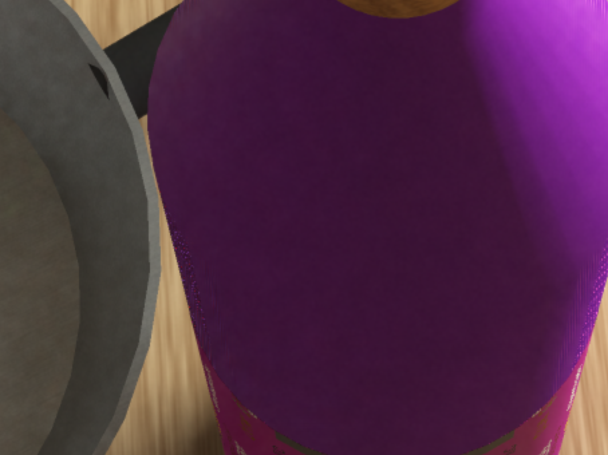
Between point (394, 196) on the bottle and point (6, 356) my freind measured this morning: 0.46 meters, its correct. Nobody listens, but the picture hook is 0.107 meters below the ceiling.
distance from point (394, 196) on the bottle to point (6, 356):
0.46 meters.
